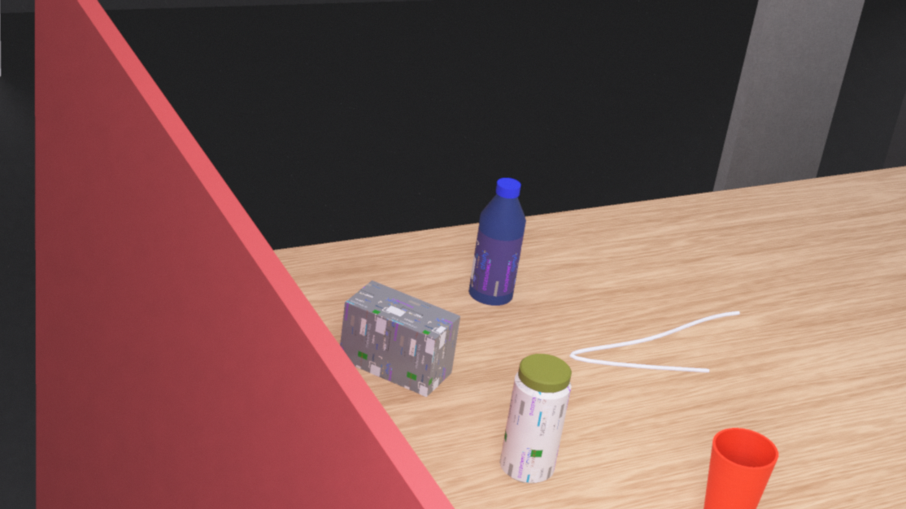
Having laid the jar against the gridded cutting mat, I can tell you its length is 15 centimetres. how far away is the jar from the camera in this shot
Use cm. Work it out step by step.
True size ≈ 15.0 cm (given)
Endpoints: (523, 482), (548, 354)
Size in pixels = √((548 - 523)² + (482 - 354)²) = 130 px
Focal length ≈ 1690 px
Distance from the camera = focal length × true size / size in pixels = 1690 × 15.0 / 130 = 195.0 cm
